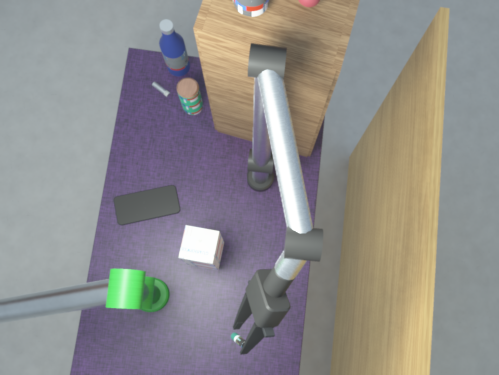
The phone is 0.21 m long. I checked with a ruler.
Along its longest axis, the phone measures 0.21 m.
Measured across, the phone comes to 0.1 m.
